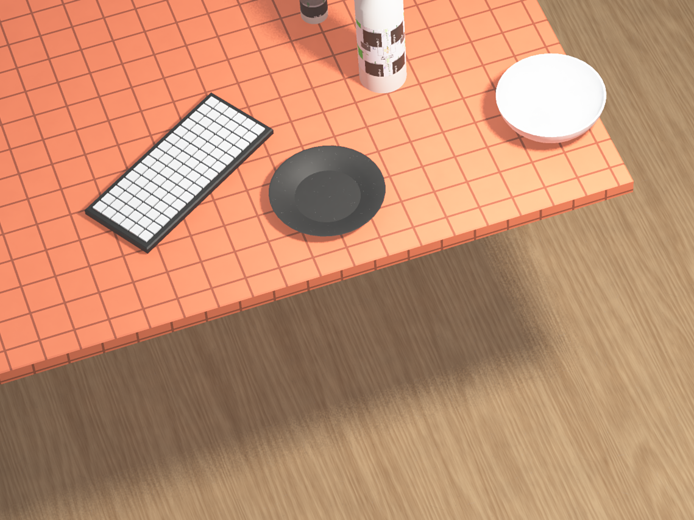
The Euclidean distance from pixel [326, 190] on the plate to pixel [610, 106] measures 4 feet.
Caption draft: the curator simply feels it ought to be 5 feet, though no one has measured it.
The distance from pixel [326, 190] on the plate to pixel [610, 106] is 4 feet.
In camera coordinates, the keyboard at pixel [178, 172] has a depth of 14 feet.
